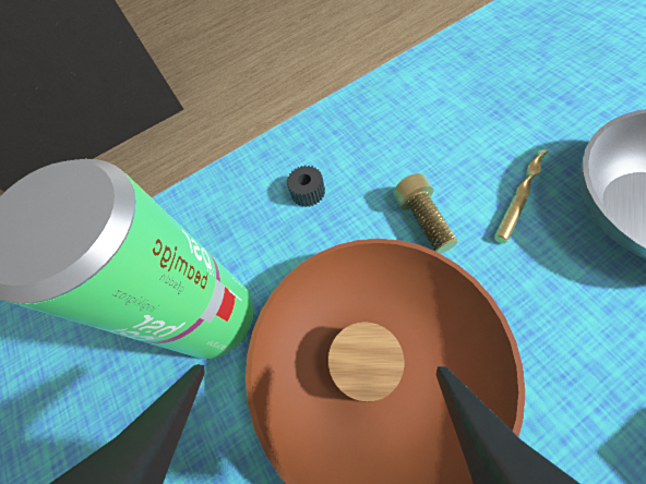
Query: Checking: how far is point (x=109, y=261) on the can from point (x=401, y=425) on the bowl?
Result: approx. 0.16 m
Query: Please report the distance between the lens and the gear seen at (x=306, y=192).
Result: approx. 0.24 m
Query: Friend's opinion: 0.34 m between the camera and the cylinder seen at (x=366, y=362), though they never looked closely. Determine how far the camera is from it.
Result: approx. 0.18 m
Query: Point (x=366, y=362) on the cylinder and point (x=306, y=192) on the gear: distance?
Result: approx. 0.12 m
